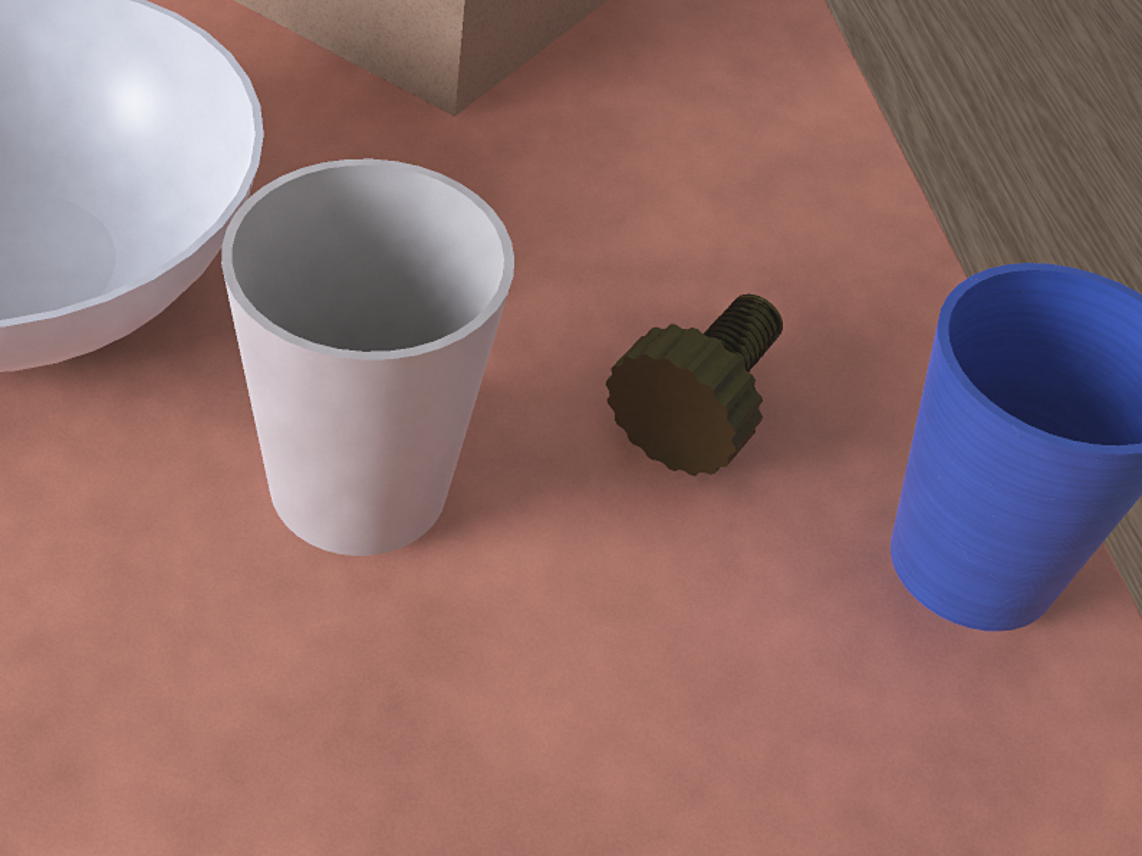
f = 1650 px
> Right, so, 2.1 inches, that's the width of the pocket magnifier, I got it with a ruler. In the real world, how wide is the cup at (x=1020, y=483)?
About 2.6 inches.
